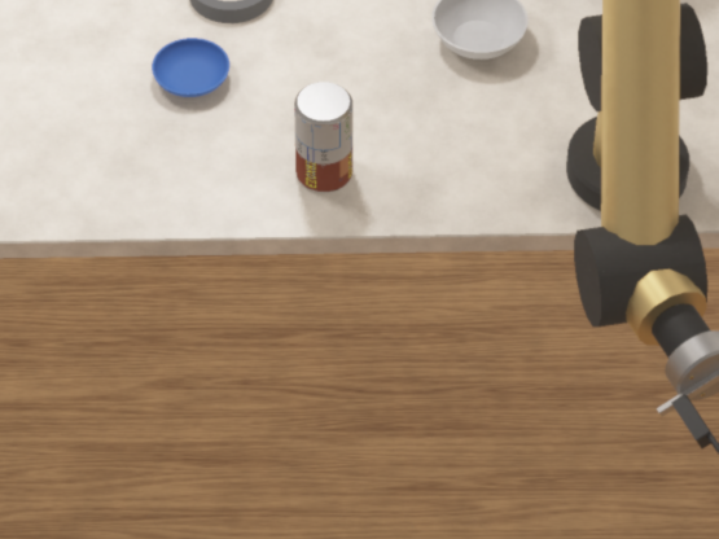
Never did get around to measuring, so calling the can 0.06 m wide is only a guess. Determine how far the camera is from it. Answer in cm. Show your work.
Actual span ~ 6.4 cm
Opposite edges: (296, 137), (353, 137)
Apparent span = 353 - 296 = 57 px
Focal length ~ 2250 px
Distance = focal length * actual span / apparent span = 2250 * 6.4 / 57 = 252.6 cm
